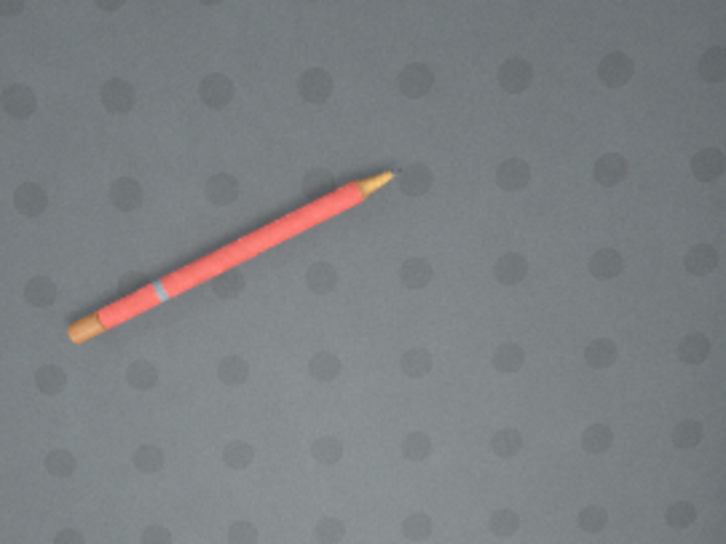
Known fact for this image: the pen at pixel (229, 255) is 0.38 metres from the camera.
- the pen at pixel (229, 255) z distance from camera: 0.38 metres
